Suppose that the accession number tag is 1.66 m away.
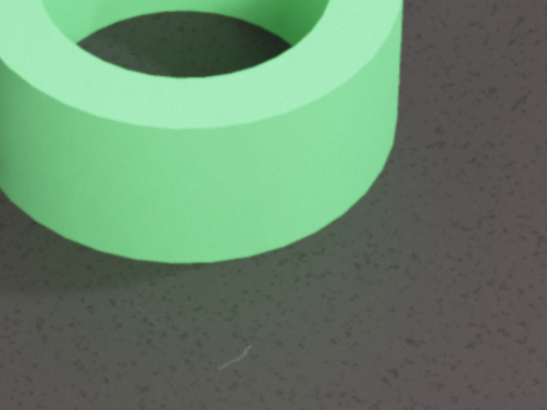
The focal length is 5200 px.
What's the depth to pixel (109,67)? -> ~1.31 m
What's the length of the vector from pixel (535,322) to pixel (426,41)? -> ~0.11 m
